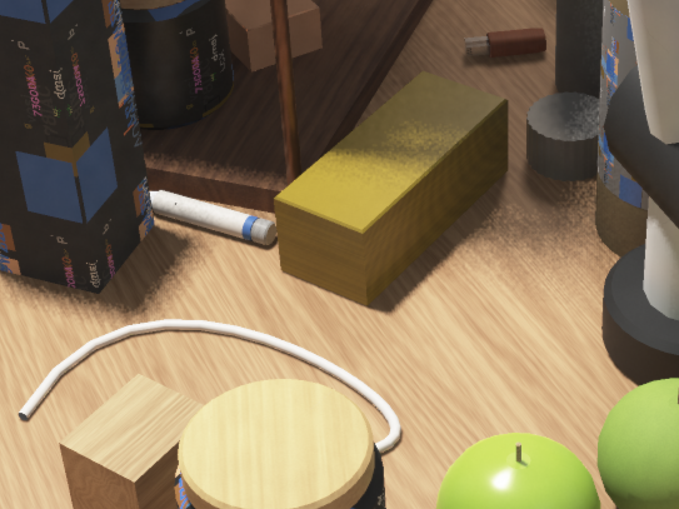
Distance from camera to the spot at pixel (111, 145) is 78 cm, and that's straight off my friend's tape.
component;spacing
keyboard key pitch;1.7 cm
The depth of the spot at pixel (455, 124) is 81 cm.
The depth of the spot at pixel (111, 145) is 78 cm.
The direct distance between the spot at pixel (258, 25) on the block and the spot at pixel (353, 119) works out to 6.5 cm.
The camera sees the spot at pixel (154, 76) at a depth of 84.5 cm.
